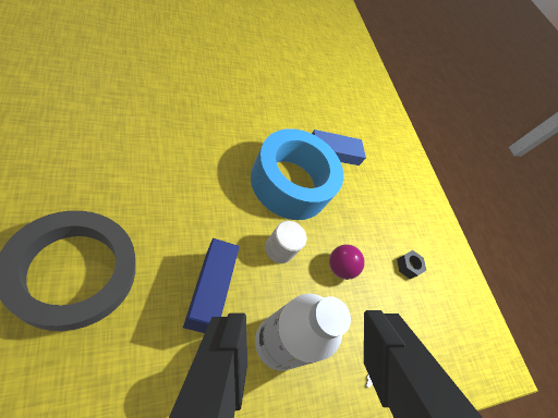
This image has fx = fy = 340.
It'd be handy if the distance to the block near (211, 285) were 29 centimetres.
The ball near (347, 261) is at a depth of 39.2 centimetres.
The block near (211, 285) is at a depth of 31.9 centimetres.
